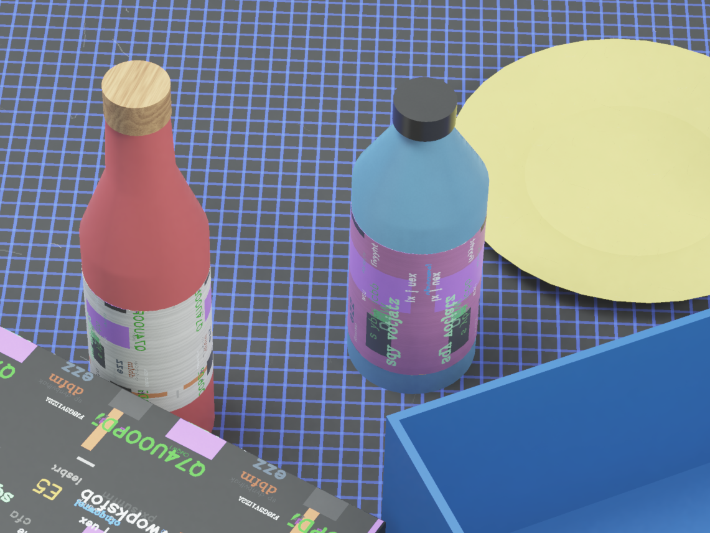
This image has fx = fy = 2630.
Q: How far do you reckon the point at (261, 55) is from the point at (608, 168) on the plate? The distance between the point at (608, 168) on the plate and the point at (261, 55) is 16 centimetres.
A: 16 centimetres
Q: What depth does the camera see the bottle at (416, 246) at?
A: 94.4 centimetres
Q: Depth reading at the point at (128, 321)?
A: 92.1 centimetres
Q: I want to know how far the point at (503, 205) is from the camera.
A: 106.3 centimetres
